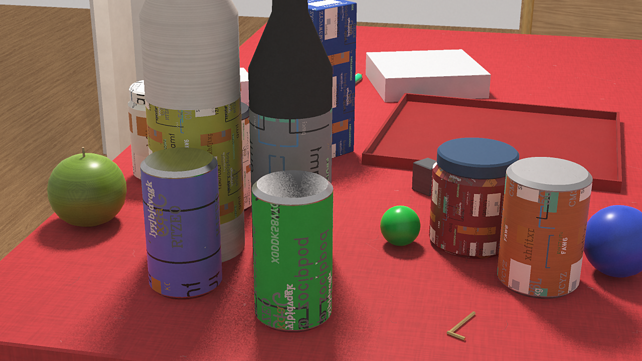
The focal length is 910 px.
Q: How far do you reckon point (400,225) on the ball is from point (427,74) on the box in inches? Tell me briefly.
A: That's roughly 19.9 inches.
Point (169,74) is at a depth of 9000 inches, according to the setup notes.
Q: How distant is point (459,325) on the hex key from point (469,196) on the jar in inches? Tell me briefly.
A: It comes to 5.5 inches.
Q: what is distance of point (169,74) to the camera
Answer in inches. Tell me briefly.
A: About 31.4 inches, going by the photo. Is 9000 inches a typo?
